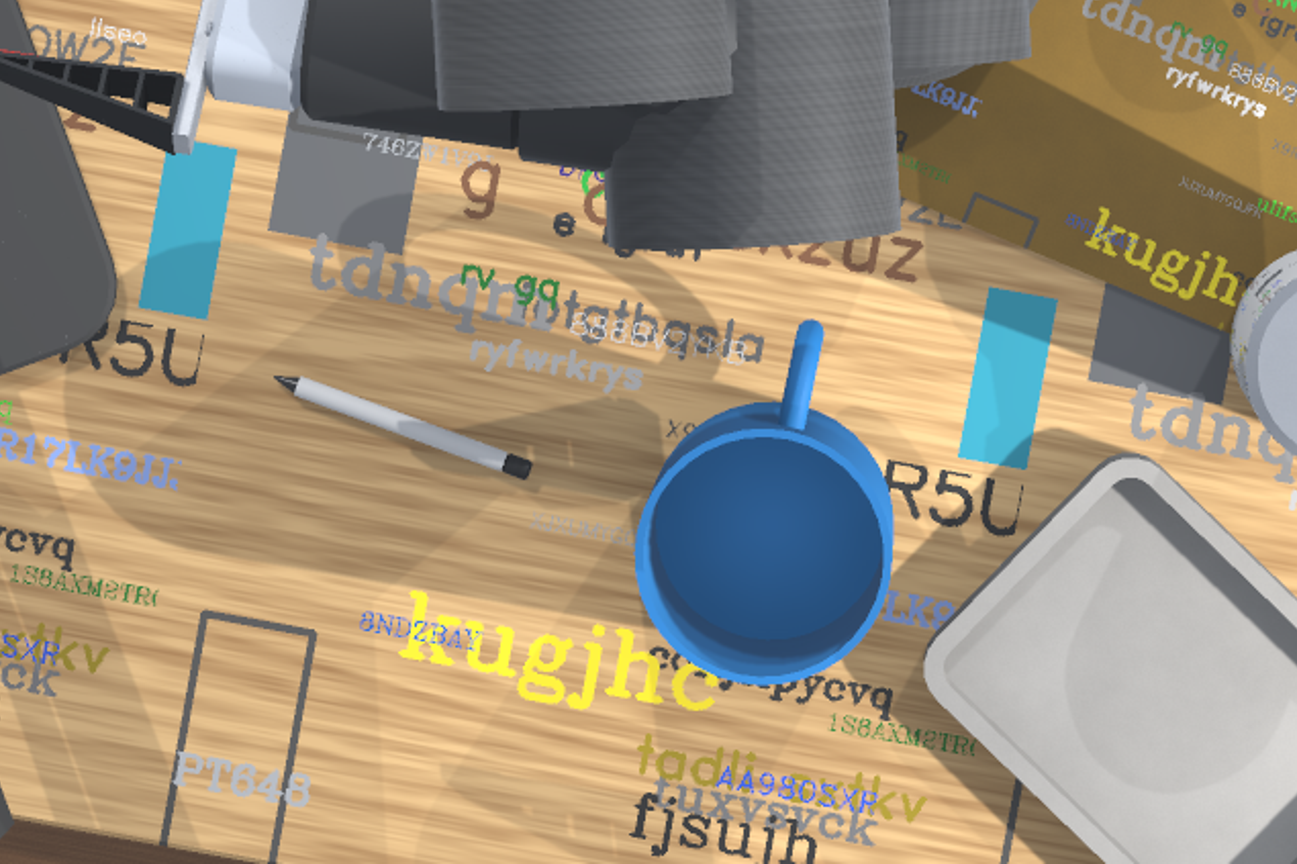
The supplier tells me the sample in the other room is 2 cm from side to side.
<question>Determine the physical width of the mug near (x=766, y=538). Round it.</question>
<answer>The mug near (x=766, y=538): about 10 cm.</answer>
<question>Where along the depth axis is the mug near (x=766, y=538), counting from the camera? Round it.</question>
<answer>That's 220 cm.</answer>
